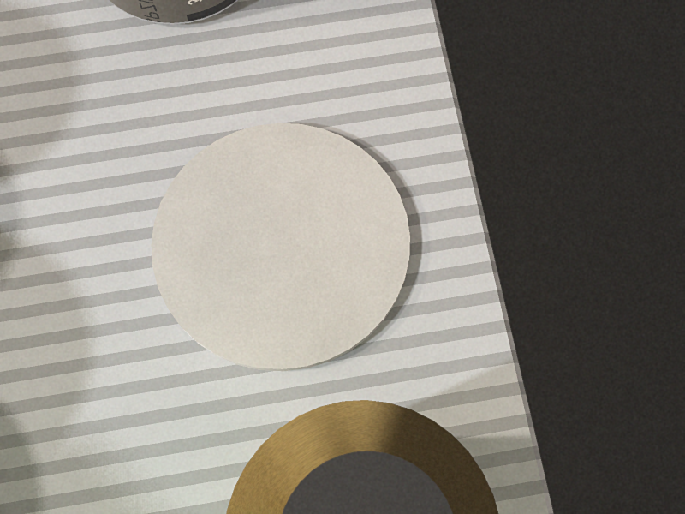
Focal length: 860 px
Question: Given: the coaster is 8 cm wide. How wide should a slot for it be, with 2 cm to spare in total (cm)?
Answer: 10

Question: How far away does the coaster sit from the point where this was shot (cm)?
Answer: 27

